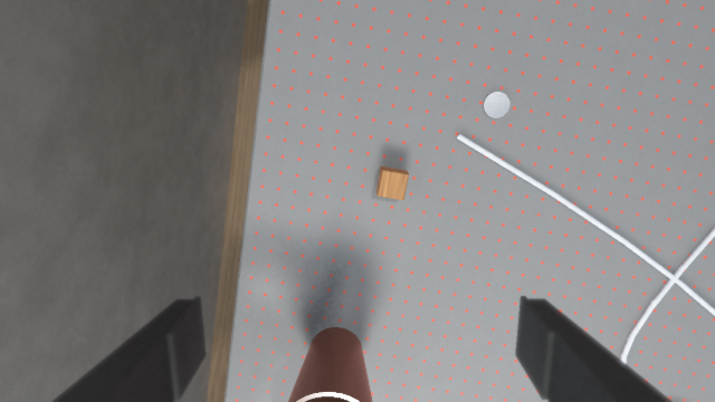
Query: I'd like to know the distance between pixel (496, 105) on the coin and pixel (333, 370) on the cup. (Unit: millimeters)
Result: 227
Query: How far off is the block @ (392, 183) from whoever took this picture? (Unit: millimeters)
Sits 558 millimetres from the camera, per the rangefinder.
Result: 558
